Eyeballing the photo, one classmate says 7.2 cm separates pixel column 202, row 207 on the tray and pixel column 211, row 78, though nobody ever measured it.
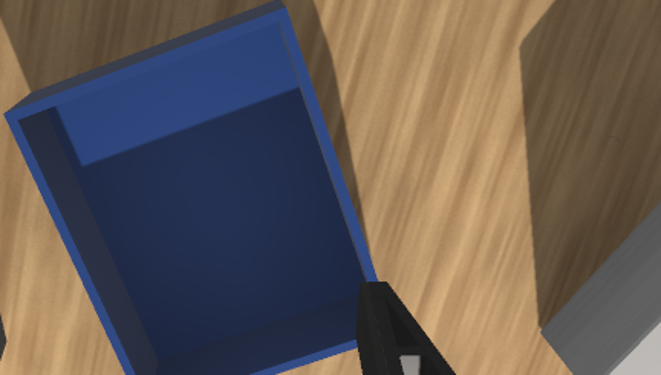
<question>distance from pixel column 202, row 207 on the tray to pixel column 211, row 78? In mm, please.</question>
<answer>About 41 millimetres</answer>
